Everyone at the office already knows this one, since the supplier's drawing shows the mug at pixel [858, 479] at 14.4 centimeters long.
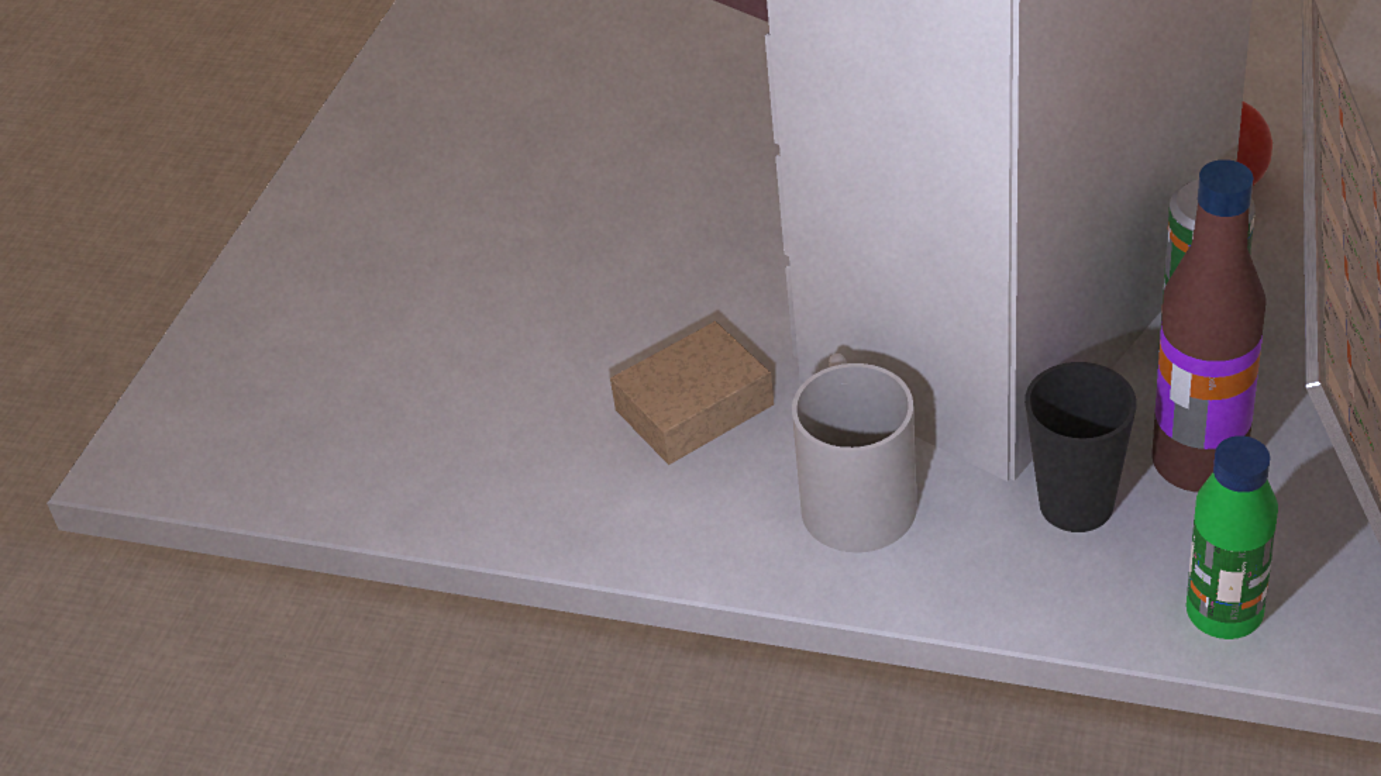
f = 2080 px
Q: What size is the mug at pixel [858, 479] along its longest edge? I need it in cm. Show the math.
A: True size = 14.4 cm, as given
No estimate is needed, so the answer is 14.4 cm.
